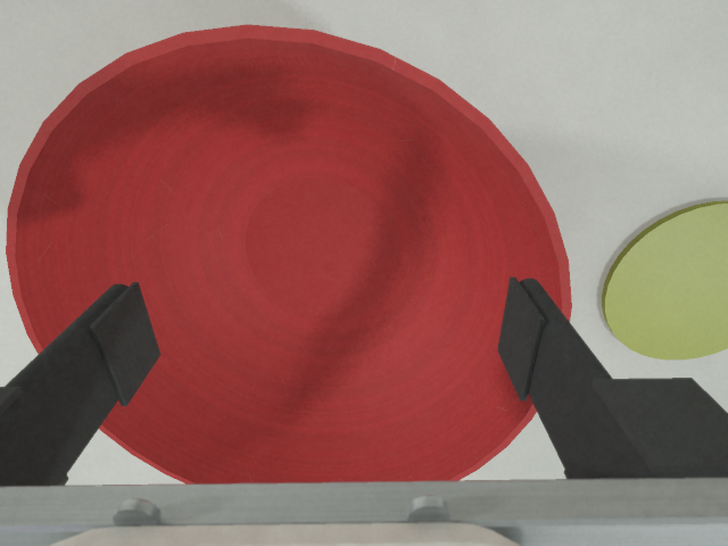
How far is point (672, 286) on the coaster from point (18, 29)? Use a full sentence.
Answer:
Between point (672, 286) on the coaster and point (18, 29), the distance is 0.327 m.
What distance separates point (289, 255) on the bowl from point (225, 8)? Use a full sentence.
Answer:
Point (289, 255) on the bowl and point (225, 8) are 0.111 m apart.
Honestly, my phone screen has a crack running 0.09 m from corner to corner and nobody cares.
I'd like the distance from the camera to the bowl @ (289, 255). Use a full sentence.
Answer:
Relative to the camera, the bowl @ (289, 255) sits at a depth of 0.216 m.
